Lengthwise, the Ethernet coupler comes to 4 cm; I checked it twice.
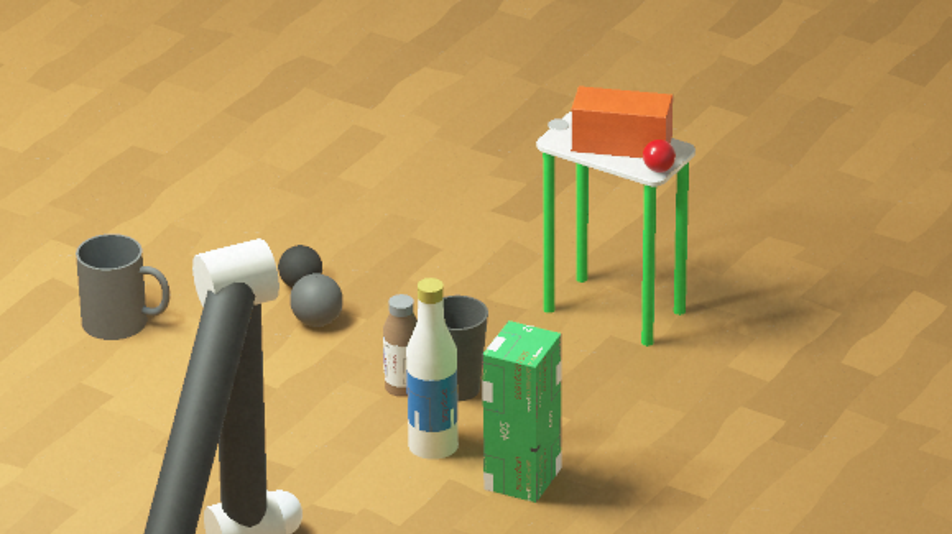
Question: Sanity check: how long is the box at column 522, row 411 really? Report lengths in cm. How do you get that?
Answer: Depth ≈ 476.4 cm
Edge pixels: (522, 324), (522, 498)
Span in the image = 498 - 324 = 174 px
Focal length ≈ 4060 px
Real span = depth × span in the image / focal length = 476.4 × 174 / 4060 = 20.4 cm
